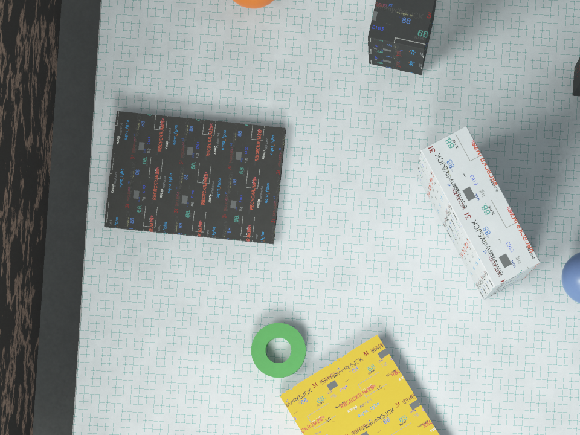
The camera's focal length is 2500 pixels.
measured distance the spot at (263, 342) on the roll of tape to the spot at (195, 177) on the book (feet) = 0.7
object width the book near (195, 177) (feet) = 0.5
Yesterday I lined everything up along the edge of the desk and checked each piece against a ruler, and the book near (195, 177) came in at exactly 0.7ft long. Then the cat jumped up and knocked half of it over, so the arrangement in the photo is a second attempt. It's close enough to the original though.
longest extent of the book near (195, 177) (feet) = 0.7
